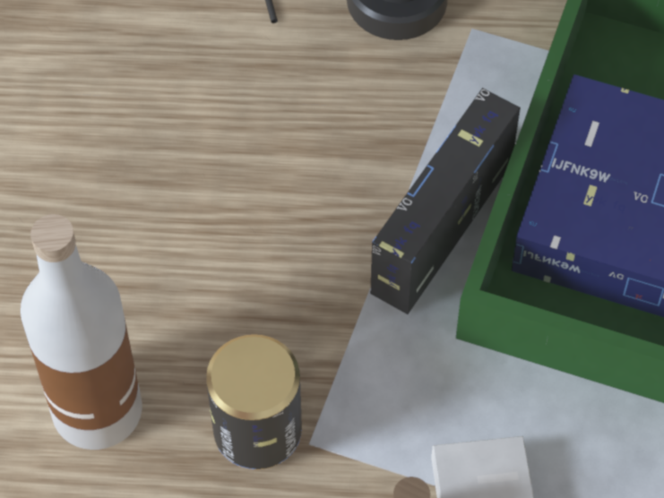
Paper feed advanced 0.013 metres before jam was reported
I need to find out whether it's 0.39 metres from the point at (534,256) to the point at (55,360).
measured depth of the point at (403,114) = 1.79 metres
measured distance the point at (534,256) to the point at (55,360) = 0.43 metres
